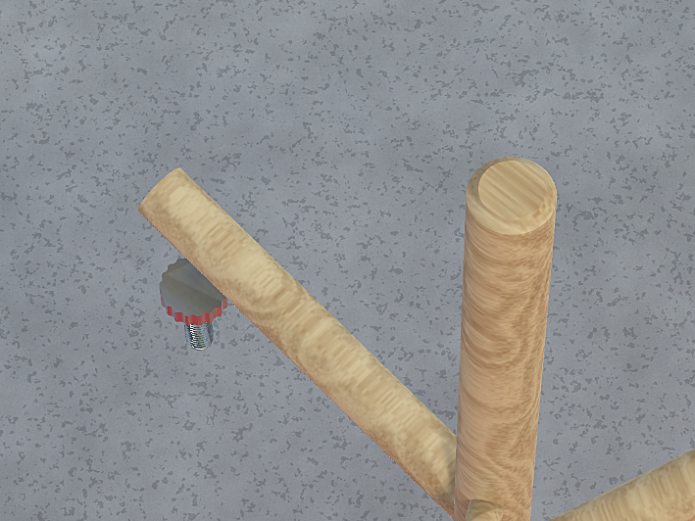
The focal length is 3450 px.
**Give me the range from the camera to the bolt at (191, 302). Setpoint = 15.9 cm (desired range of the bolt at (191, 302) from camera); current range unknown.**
70 cm

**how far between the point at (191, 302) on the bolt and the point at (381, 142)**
121.2 cm

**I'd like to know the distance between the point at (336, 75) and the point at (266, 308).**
125.3 cm

